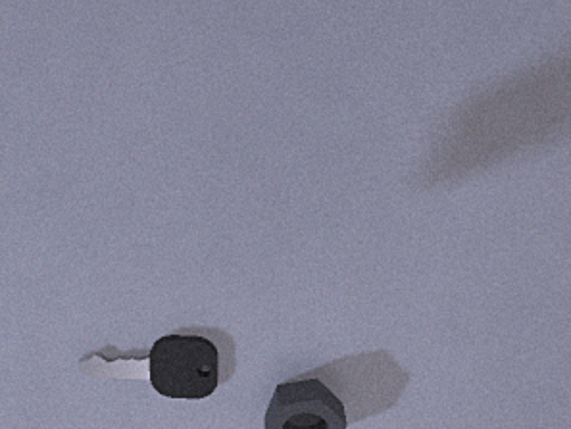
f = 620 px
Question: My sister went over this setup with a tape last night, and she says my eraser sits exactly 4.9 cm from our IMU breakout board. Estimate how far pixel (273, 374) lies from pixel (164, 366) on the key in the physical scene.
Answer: 3 cm

